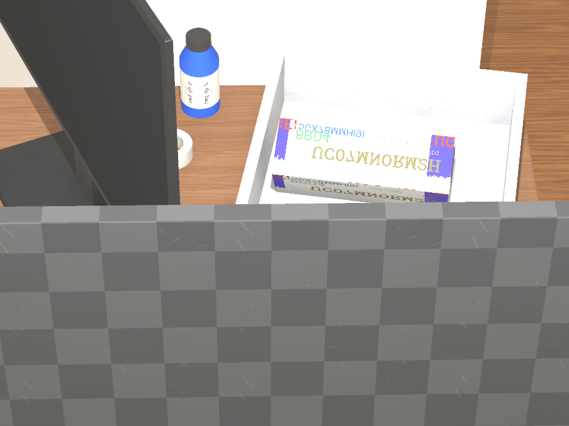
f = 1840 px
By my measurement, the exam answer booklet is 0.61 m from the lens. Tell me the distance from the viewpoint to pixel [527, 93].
3.42 m
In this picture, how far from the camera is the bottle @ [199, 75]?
2.17 m
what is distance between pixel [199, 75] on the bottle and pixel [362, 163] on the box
0.24 m
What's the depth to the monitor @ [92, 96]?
1.9 m
